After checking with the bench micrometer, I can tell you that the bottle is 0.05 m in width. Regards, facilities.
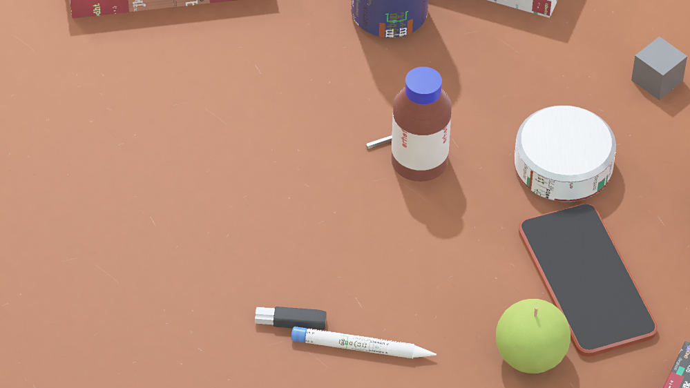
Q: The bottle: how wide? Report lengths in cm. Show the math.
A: Actual size: about 5.0 cm (given)
So the width is 5.0 cm.
